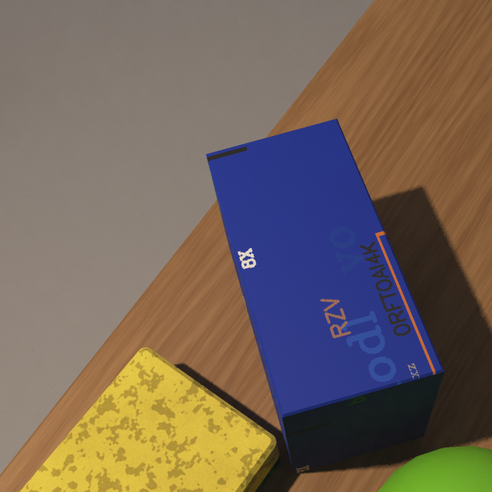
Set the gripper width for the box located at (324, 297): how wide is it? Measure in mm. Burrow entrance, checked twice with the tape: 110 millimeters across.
59 millimeters
